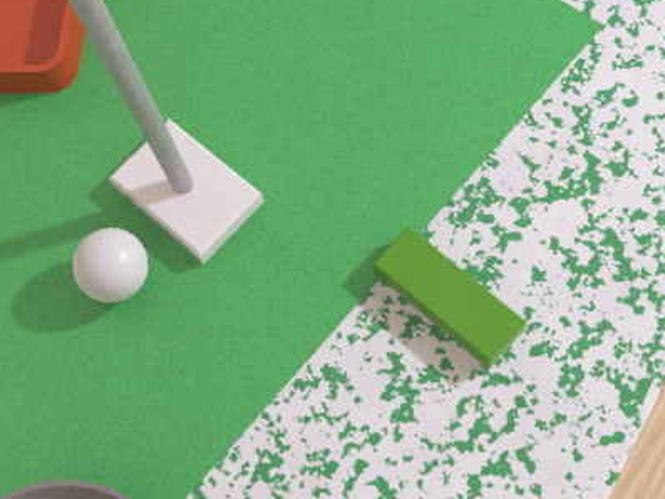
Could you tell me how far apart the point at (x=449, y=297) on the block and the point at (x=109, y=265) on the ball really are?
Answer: 0.189 m
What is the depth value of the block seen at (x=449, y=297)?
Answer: 0.562 m
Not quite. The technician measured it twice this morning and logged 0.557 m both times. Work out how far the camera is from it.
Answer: 0.557 m
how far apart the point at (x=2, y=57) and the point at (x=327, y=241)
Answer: 0.255 m
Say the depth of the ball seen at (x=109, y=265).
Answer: 0.556 m
